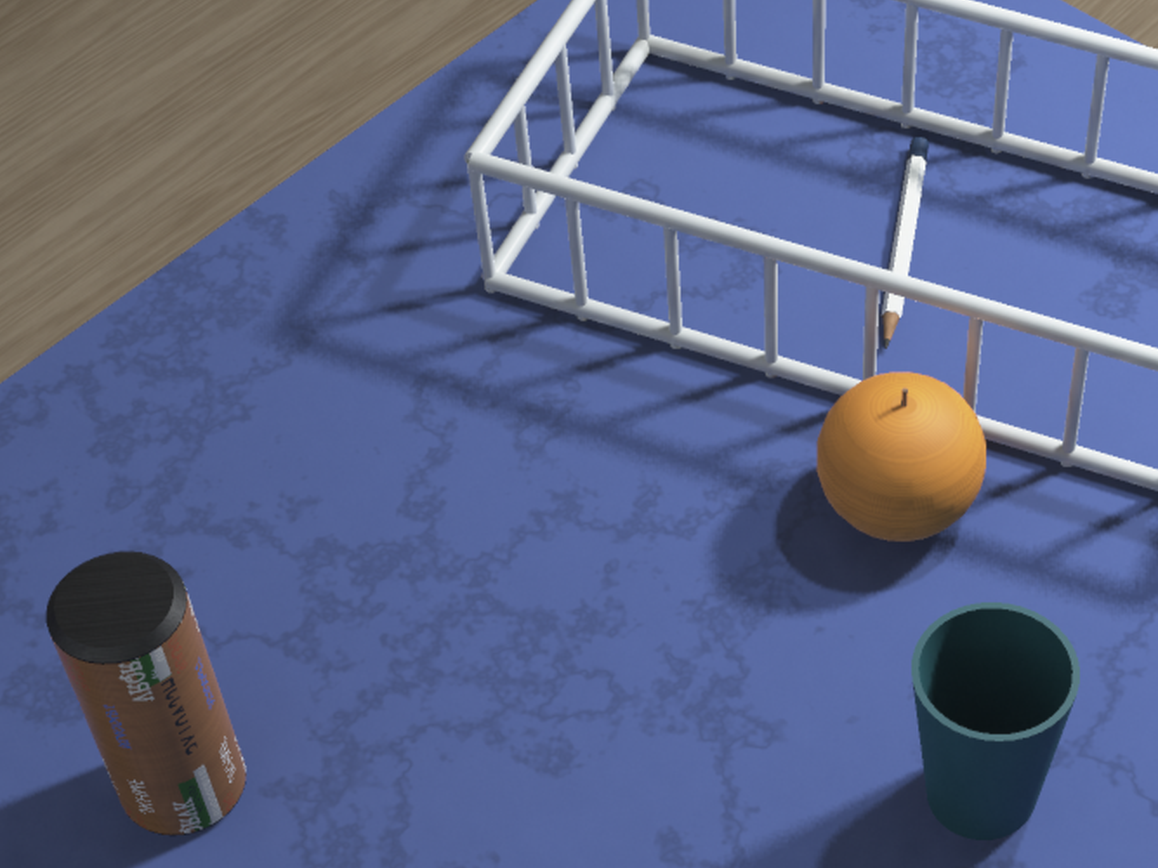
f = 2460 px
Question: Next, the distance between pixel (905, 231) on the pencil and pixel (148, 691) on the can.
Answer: Somewhere around 47 cm.

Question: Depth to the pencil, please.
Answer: It's about 123.1 cm away.

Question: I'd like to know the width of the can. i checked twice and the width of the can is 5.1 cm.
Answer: It's 5.1 cm.

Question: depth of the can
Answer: That's 93.7 cm.

